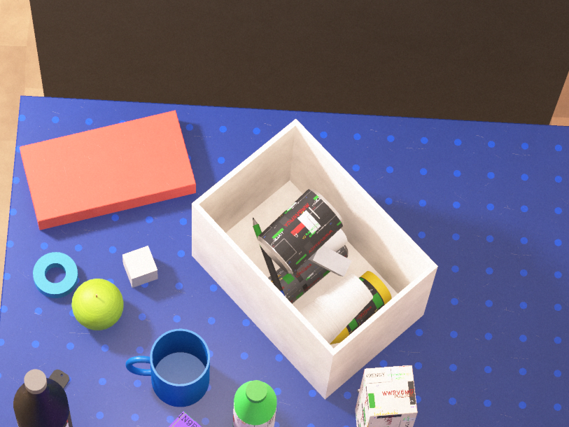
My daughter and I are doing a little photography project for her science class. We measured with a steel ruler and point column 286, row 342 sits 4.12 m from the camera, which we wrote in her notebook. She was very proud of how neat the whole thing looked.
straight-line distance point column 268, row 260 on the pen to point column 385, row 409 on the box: 0.41 m.
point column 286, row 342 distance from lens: 4.12 m.
